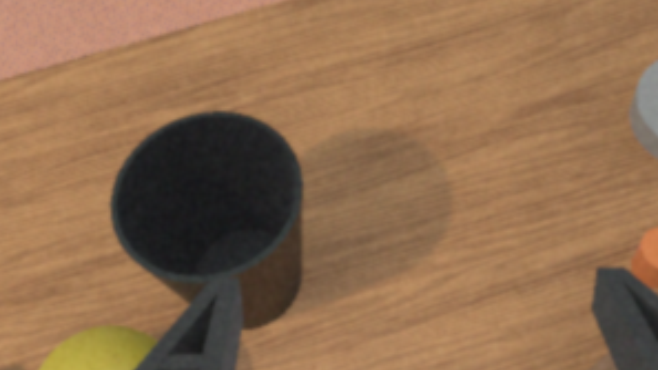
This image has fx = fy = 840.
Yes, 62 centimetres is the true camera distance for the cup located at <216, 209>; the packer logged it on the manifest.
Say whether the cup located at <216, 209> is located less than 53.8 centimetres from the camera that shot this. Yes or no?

no

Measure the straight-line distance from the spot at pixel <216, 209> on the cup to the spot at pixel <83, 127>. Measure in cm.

17.1

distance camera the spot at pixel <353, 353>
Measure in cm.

59.6

